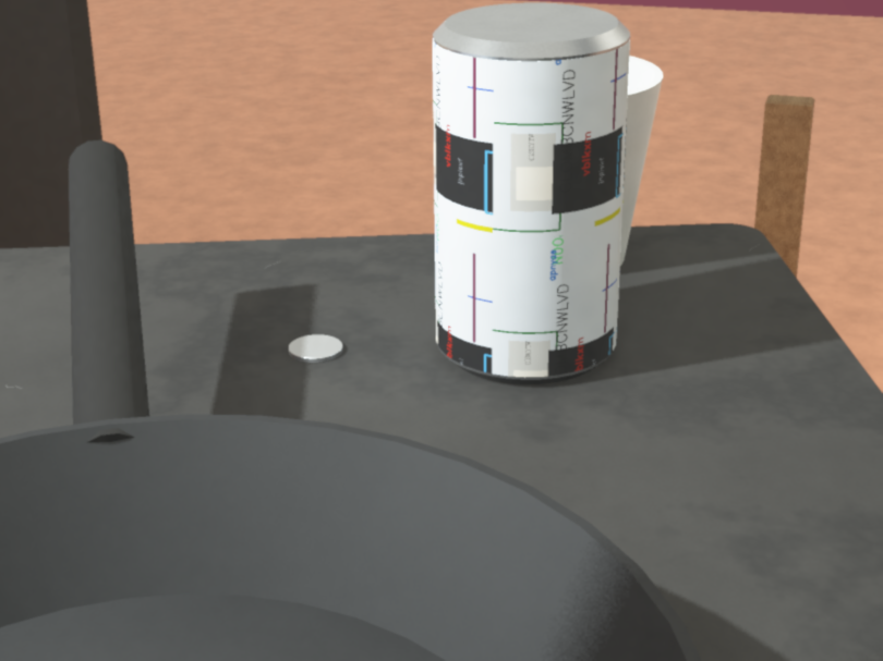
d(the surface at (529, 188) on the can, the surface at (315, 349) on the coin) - 10.9 cm.
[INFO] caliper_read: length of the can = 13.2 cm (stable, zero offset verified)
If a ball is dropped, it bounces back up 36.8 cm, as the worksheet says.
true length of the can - 13.2 cm.
